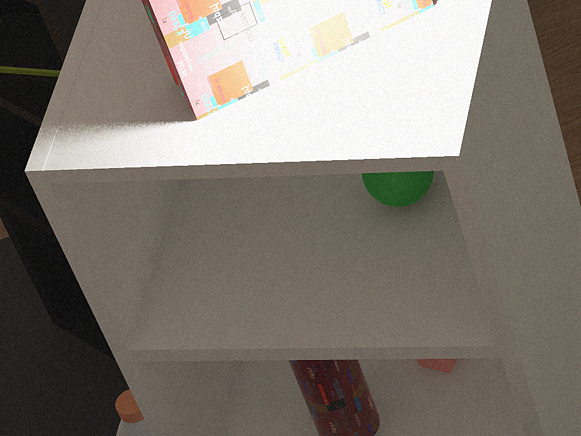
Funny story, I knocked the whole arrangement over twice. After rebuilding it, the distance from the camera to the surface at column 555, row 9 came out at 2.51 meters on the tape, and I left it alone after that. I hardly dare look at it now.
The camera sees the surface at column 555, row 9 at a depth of 2.51 meters.
